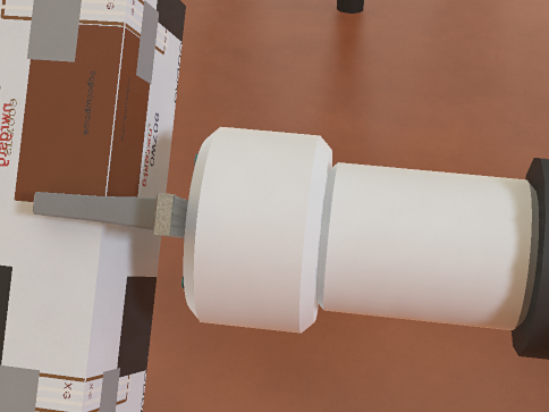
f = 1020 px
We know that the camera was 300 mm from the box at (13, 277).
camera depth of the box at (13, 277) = 300 mm
